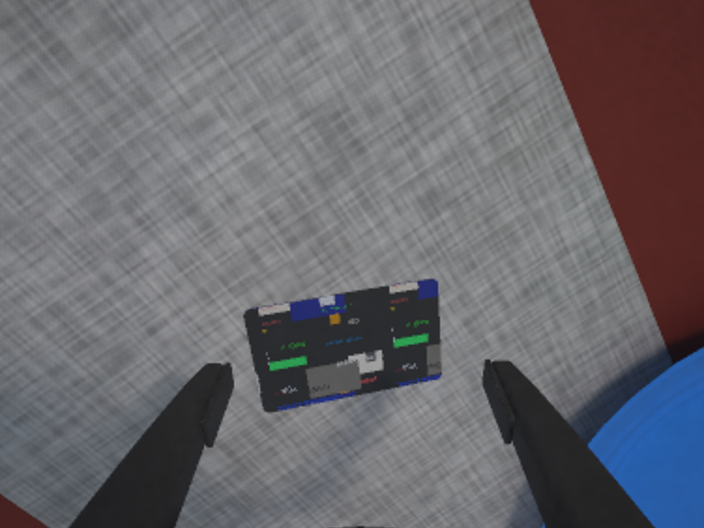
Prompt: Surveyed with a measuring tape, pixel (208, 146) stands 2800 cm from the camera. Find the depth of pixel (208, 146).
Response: That 2800 cm doesn't fit this picture. I'd estimate 16.3 cm.

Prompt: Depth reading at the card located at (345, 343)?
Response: Its depth is about 20.2 cm.

